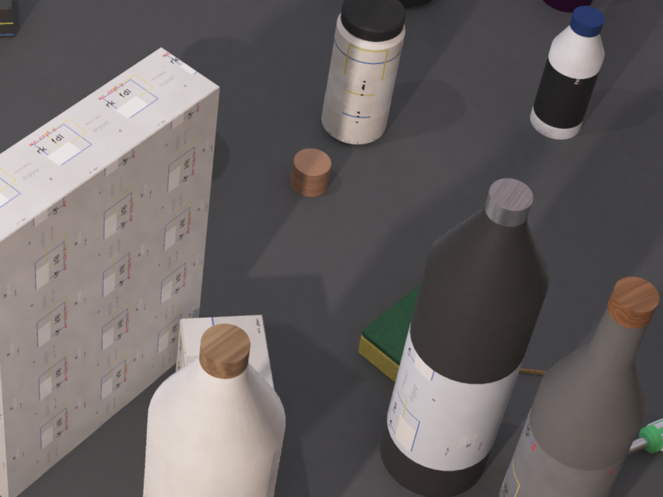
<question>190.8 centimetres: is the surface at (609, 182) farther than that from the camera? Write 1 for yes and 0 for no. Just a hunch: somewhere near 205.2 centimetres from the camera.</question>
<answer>0</answer>
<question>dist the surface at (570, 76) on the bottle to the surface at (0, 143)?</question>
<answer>53.9 centimetres</answer>
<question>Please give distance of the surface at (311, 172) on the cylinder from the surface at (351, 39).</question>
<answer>12.7 centimetres</answer>
